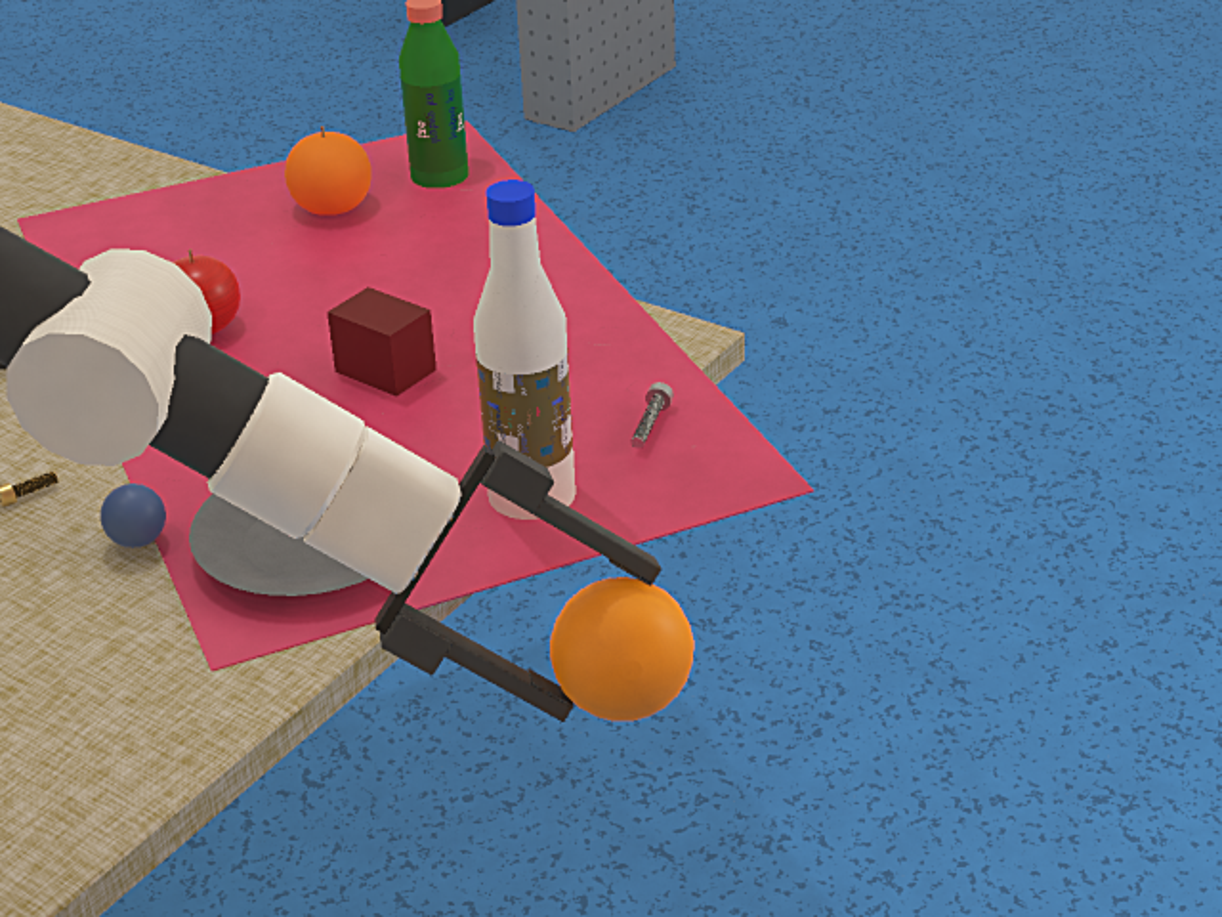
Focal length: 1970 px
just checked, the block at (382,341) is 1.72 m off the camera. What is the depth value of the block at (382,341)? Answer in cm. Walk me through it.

Depth = 172.0 cm (given)
There's nothing to calculate: the depth is 172.0 cm.
